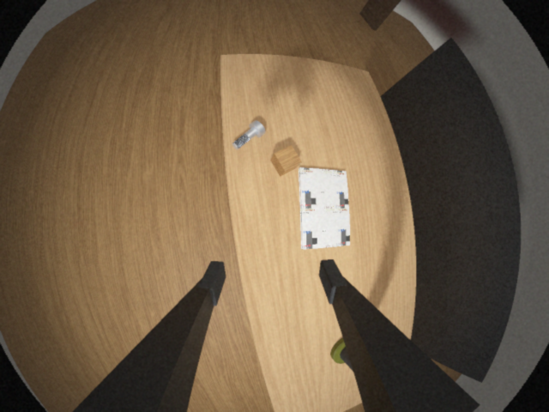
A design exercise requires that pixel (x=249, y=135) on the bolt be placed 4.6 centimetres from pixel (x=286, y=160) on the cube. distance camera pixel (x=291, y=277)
about 39.4 centimetres
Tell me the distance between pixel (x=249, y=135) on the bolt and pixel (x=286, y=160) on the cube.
about 9.6 centimetres
